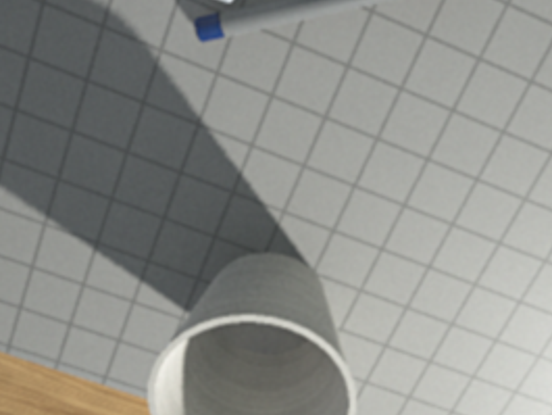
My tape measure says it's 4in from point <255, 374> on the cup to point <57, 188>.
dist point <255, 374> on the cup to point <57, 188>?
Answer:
4in
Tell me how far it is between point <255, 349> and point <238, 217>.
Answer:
2.2in
